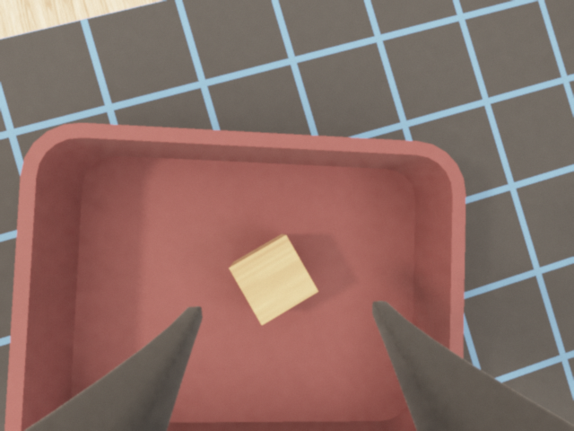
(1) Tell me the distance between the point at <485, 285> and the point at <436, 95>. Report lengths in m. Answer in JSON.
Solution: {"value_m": 0.121}
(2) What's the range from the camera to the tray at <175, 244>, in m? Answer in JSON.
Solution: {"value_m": 0.206}
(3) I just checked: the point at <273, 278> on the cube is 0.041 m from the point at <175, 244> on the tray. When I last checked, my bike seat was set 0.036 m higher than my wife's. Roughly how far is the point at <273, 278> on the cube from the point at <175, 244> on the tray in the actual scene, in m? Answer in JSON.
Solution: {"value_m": 0.041}
